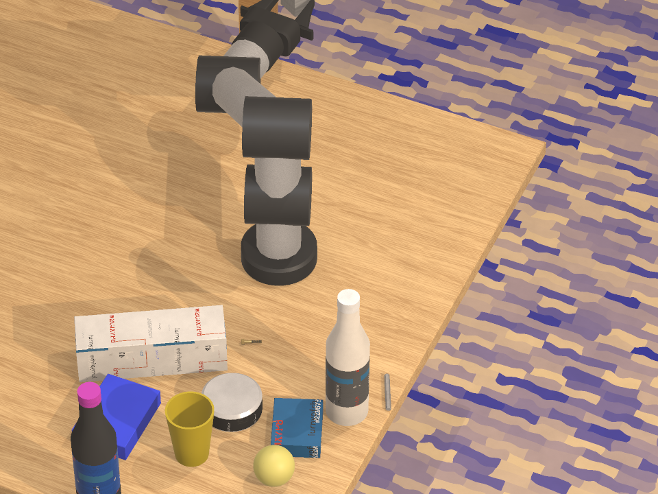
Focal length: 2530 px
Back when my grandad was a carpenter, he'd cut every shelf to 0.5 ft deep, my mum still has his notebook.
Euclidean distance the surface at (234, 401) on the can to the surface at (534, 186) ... 5.1 ft.
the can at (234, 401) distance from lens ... 11.5 ft.
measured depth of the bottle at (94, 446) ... 10.8 ft.
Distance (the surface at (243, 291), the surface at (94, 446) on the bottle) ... 1.6 ft.
